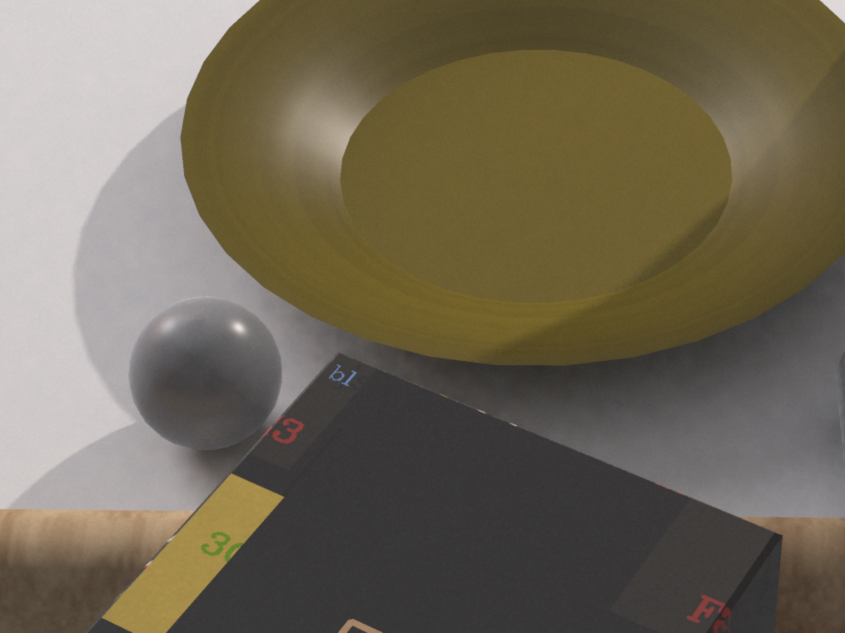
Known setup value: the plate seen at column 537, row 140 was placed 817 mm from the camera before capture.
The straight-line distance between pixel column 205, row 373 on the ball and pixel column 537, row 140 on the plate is 163 mm.
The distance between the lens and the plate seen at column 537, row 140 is 817 mm.
